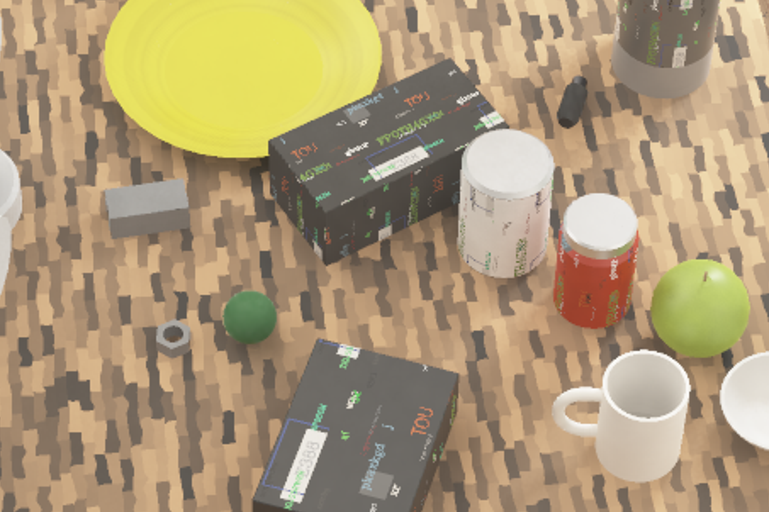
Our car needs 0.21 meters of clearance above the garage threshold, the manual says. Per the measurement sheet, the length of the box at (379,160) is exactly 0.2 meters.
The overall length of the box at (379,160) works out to 0.2 meters.
